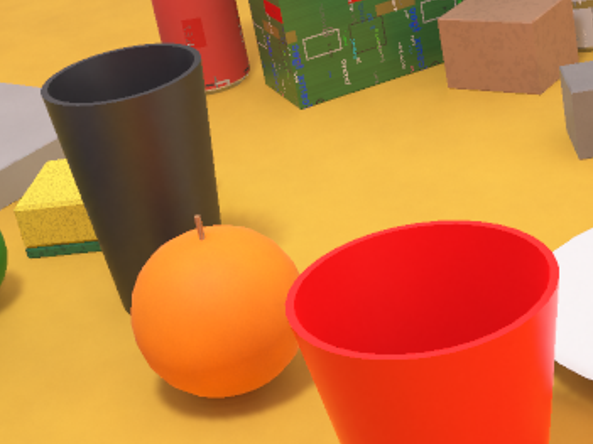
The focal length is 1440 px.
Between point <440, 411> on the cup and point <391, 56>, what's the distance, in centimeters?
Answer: 45.9 centimeters
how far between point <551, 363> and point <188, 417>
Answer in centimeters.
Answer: 17.4 centimeters
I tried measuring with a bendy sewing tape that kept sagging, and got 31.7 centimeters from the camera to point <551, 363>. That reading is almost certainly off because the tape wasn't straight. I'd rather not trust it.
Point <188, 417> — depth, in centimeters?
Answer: 59 centimeters
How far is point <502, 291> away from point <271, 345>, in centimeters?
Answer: 10.3 centimeters
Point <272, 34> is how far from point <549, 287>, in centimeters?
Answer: 44.3 centimeters
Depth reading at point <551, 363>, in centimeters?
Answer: 47.6 centimeters
